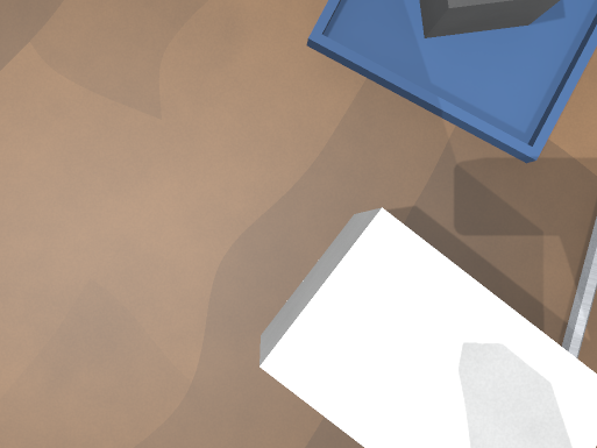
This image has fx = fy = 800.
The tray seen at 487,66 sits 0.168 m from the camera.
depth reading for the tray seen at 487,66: 0.168 m
